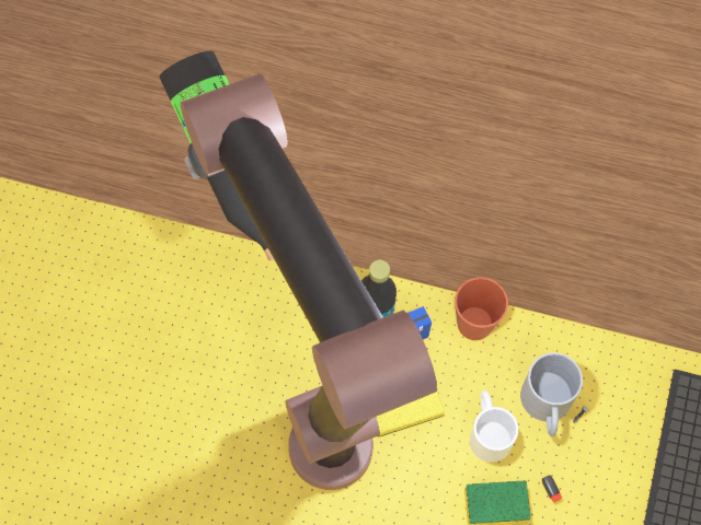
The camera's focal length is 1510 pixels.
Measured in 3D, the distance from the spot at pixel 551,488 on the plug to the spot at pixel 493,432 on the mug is 13 centimetres.
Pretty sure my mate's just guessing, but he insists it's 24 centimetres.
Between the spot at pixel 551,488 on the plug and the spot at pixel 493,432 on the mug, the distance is 13 centimetres.
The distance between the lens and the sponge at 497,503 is 230 centimetres.
